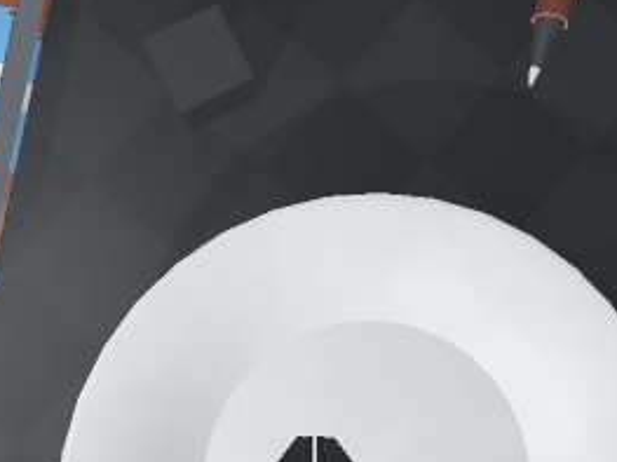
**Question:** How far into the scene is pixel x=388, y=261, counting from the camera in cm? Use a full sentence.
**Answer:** The z-distance from the camera to pixel x=388, y=261 is 20.6 centimetres.

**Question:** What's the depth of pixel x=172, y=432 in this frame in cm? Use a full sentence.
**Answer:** The distance from the camera to pixel x=172, y=432 is 20.4 centimetres.

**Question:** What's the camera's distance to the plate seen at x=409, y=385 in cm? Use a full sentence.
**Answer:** The distance from the camera to the plate seen at x=409, y=385 is 21.5 centimetres.

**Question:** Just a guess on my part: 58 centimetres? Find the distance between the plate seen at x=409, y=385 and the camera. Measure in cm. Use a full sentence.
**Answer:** The z-distance from the camera to the plate seen at x=409, y=385 is 21.5 centimetres.

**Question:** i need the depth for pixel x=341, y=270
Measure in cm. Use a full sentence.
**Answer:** In camera coordinates, pixel x=341, y=270 has a depth of 20.7 centimetres.

